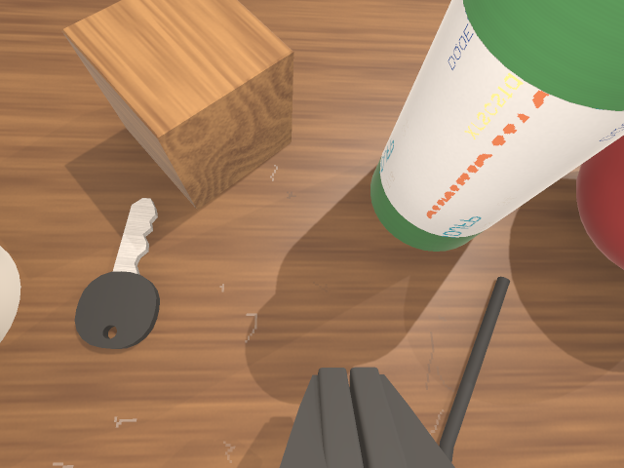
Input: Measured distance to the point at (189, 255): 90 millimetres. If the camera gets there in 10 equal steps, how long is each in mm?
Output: 9
